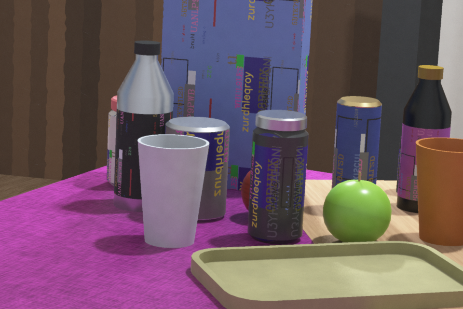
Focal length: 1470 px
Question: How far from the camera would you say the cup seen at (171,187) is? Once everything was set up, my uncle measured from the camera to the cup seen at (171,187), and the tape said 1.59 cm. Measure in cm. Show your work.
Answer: 1.59 cm can't be right, so I'll go by the picture.
Physical size ≈ 12.7 cm
Endpoints: (173, 134), (173, 247)
Size in pixels = 247 - 134 = 113 px
Distance from the camera = focal length × physical size / size in pixels = 1470 × 12.7 / 113 = 165.2 cm
